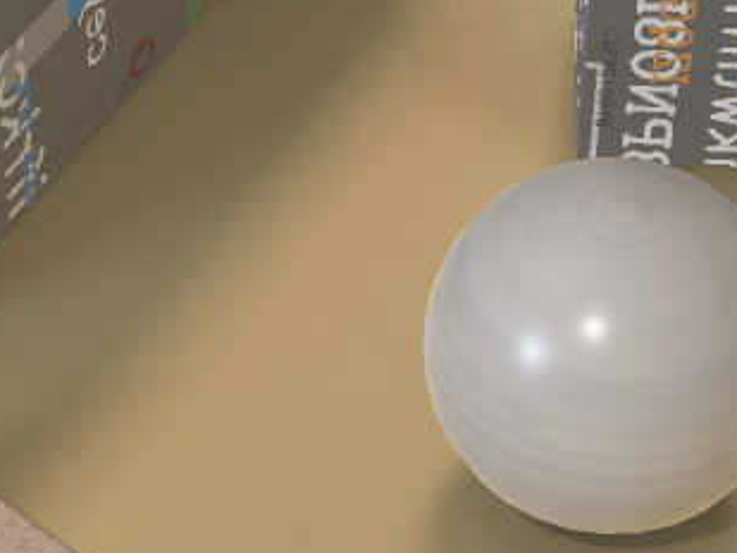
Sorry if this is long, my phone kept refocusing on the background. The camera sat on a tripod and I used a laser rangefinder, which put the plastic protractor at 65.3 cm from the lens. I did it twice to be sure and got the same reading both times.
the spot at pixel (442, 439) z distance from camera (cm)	47.9
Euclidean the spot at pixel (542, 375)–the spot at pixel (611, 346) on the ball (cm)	1.1
